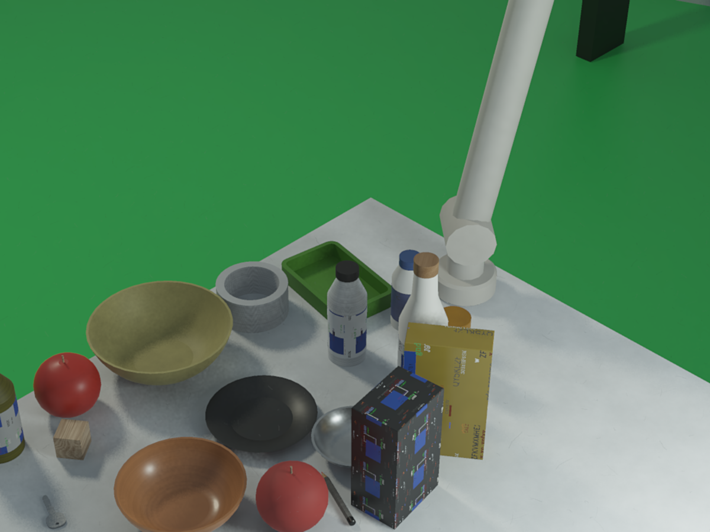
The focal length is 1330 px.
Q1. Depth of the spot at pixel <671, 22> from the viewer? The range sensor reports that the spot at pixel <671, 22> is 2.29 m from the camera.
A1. 2.29 m

